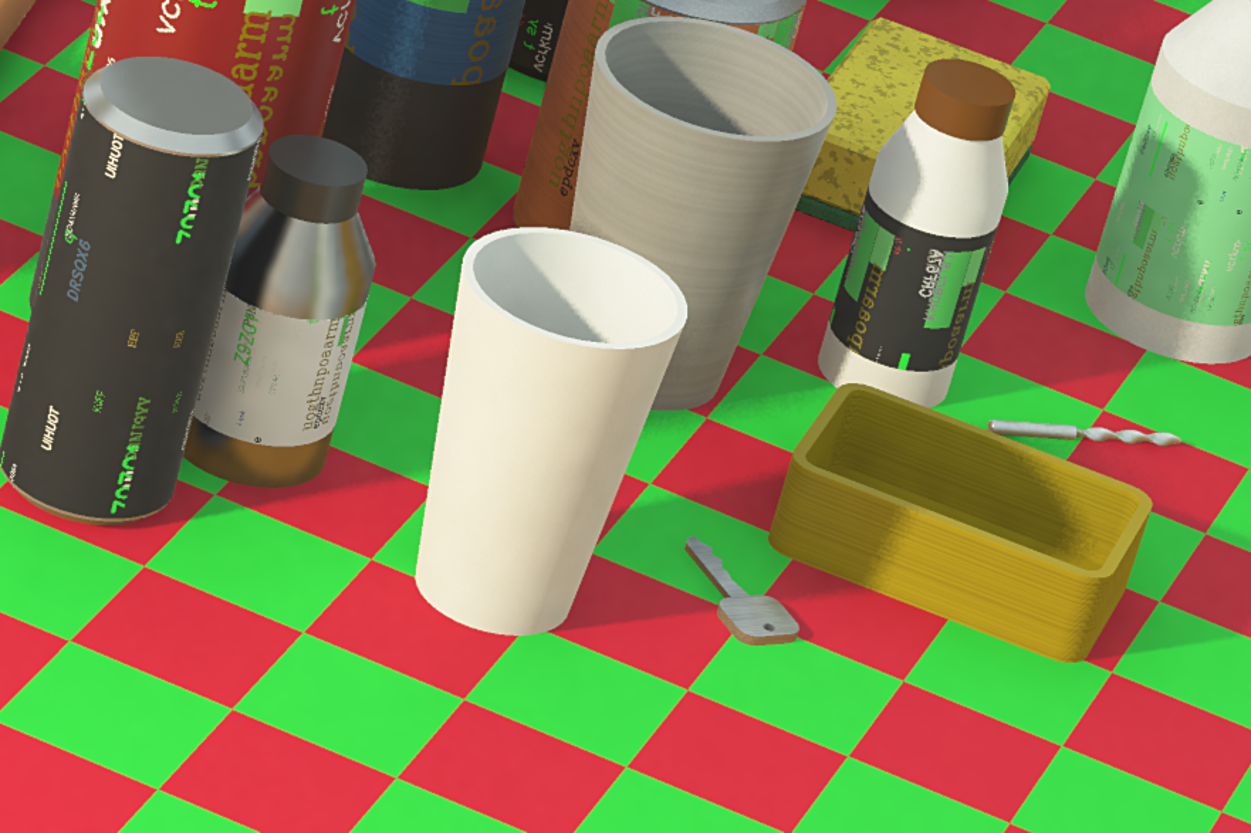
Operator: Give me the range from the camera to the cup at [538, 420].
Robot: Approx. 2 meters.
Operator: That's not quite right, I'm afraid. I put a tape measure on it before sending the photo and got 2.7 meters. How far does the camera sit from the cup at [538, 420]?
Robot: 2.7 meters.
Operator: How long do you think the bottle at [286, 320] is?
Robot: Approx. 0.15 meters.
